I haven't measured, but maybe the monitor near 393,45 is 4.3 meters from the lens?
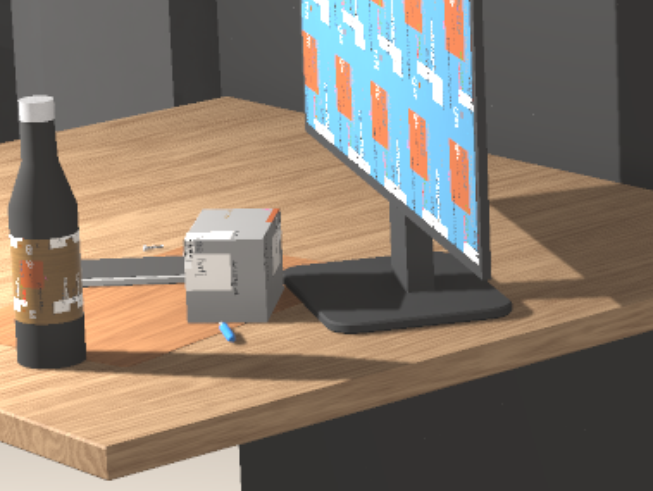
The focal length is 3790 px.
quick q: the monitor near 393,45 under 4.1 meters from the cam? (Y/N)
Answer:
Y
